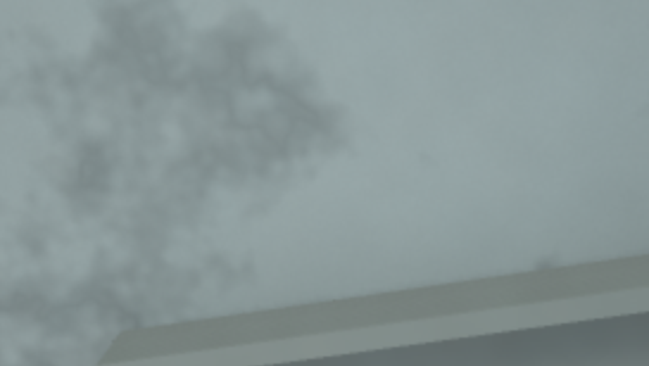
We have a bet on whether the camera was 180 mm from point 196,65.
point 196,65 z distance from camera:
167 mm
